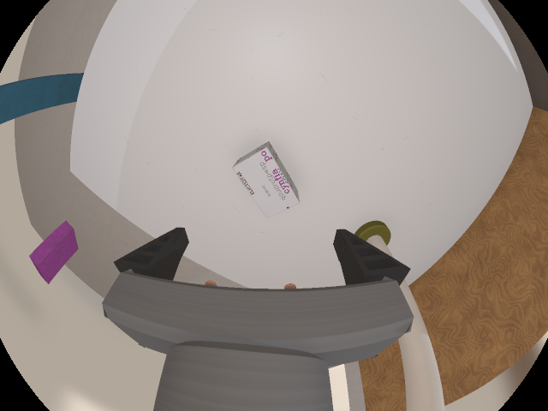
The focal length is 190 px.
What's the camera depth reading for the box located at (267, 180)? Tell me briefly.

Estimated at 27.7 cm.

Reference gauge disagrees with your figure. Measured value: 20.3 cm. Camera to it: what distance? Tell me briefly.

The answer is 20.3 cm.

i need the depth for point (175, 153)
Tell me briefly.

The depth is 22.7 cm.

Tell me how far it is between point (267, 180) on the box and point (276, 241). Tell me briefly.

It comes to 12.1 cm.

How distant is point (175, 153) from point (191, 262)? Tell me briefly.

Straight line: 115.8 cm.

